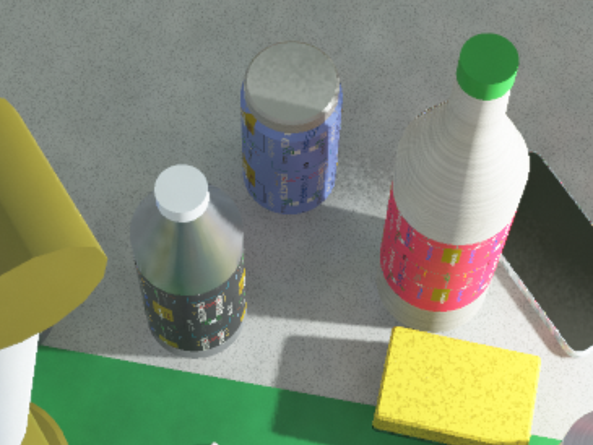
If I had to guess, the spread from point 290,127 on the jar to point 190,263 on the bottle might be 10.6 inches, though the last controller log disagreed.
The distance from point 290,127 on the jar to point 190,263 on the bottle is 4.6 inches.
